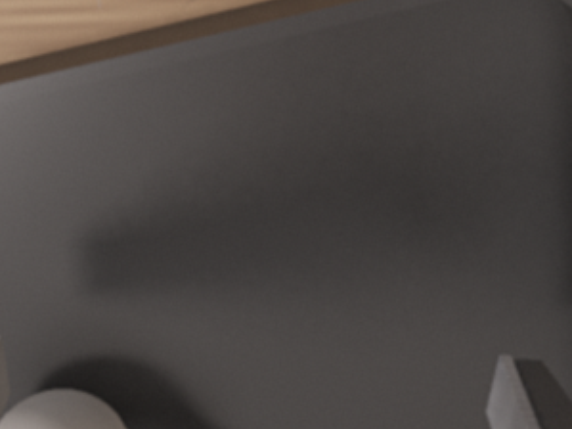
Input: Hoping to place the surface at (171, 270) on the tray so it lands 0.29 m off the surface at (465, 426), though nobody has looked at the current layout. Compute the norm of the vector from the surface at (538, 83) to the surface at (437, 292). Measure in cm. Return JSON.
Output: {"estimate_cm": 4.1}
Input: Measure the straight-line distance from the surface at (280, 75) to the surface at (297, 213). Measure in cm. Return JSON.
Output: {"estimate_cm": 2.4}
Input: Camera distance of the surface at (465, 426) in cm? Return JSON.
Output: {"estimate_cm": 15.7}
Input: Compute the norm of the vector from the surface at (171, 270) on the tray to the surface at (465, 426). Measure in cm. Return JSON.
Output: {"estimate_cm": 6.6}
